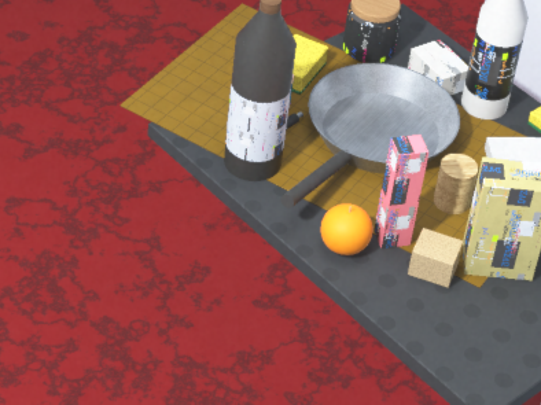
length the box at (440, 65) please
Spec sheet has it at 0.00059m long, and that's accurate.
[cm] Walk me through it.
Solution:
0.00059m can't be right, so I'll go by the picture.
Distance ≈ 267.2 cm
Edges: (415, 48), (465, 80)
Apparent size = sqrt((465 - 415)^2 + (80 - 48)^2) = 59 px
Focal length ≈ 1630 px
Physical size = distance * apparent size / focal length = 267.2 * 59 / 1630 = 9.7 cm
